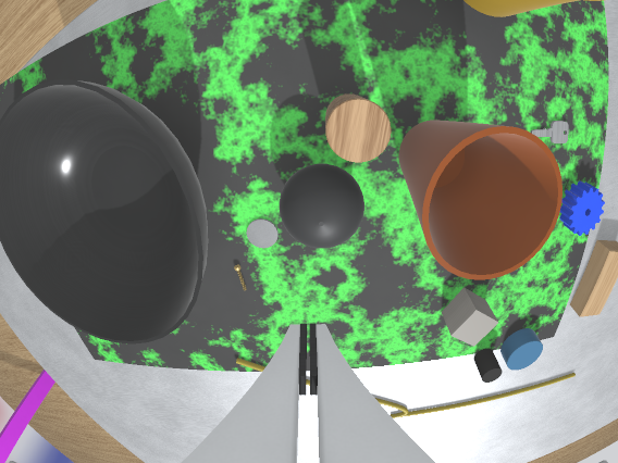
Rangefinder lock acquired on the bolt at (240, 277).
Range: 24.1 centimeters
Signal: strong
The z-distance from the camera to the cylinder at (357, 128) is 13.8 centimeters.
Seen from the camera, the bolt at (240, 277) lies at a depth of 24.1 centimeters.
